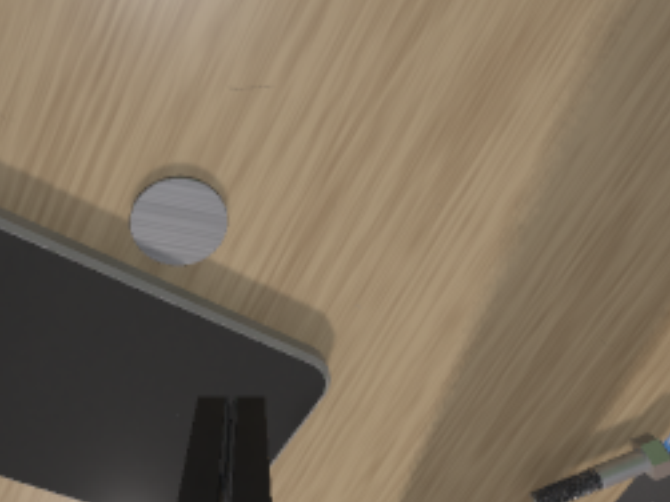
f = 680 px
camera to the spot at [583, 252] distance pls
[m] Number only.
0.212
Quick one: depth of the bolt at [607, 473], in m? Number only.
0.25
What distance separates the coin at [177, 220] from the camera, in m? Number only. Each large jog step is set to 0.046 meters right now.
0.174
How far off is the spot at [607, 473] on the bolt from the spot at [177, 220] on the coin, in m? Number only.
0.175
